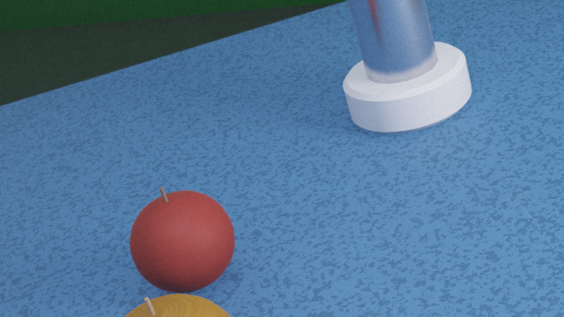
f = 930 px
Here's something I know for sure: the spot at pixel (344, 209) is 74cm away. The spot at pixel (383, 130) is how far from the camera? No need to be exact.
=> 83cm.
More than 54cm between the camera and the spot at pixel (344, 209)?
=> Yes.
